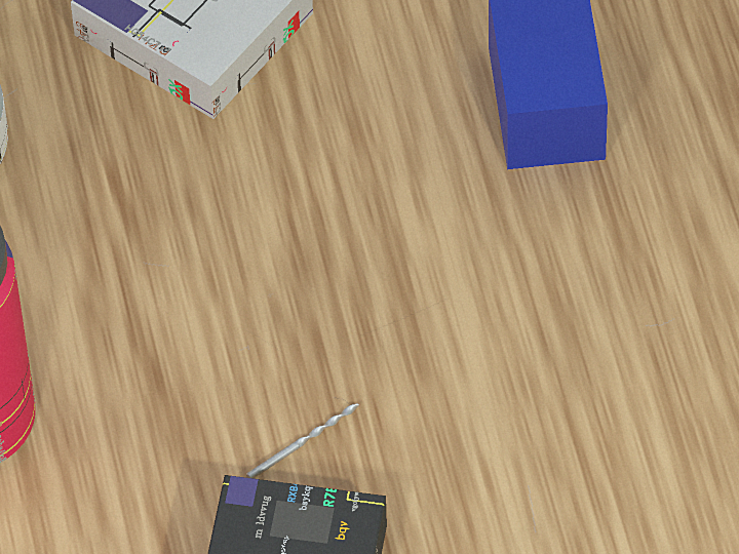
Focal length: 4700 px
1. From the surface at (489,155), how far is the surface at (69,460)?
Estimated: 0.8 feet.
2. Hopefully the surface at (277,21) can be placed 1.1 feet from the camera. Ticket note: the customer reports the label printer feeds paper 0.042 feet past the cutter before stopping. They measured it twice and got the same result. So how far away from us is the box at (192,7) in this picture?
Approximately 7.3 feet.
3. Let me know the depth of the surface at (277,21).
7.3 feet.
